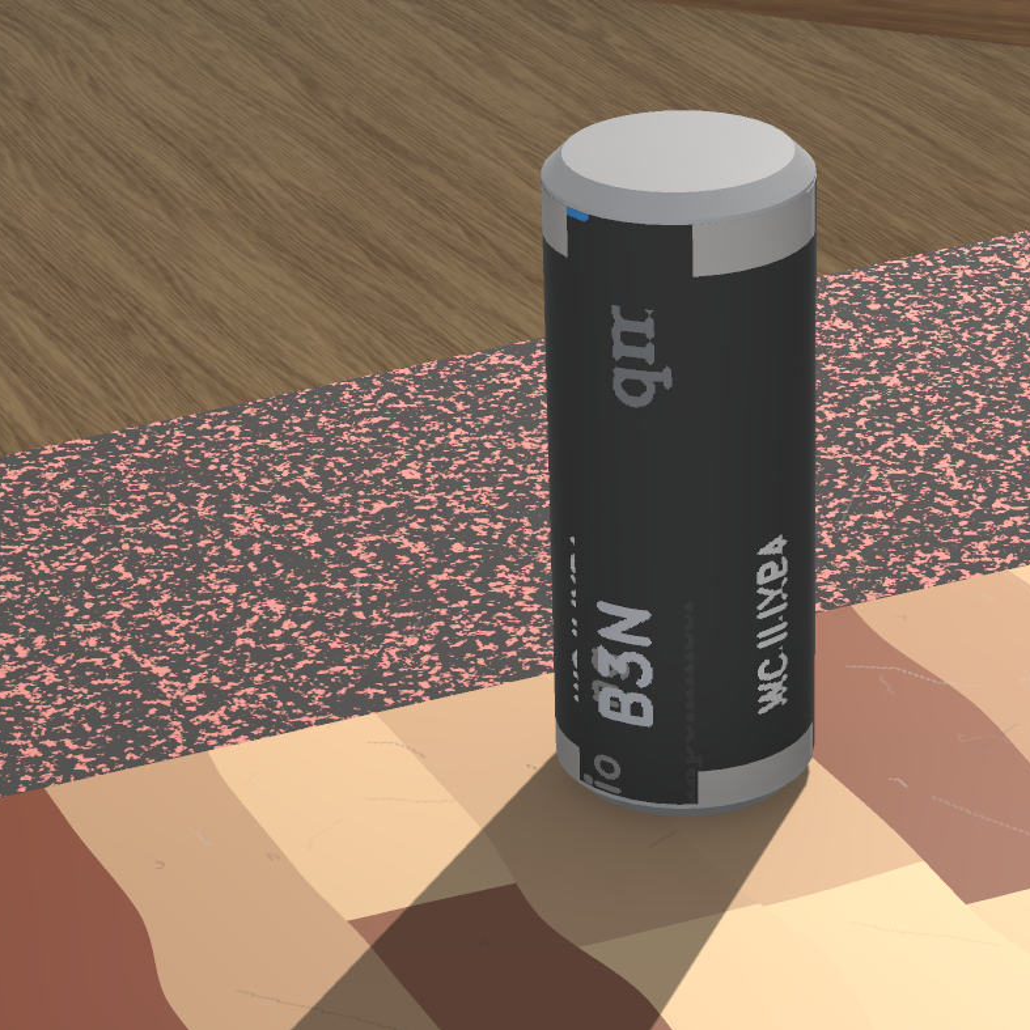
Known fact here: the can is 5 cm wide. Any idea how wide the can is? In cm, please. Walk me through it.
True span = 5.0 cm (given)
No estimate is needed, so the answer is 5.0 cm.
